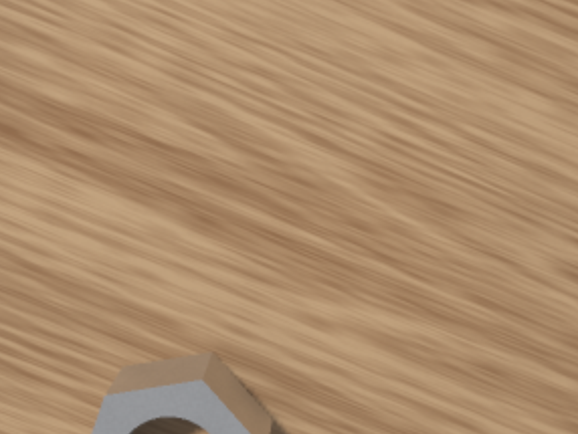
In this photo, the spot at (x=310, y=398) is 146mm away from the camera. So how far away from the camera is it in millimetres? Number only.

146

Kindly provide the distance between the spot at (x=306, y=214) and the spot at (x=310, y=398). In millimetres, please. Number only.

27

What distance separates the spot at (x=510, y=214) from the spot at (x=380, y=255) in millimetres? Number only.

19

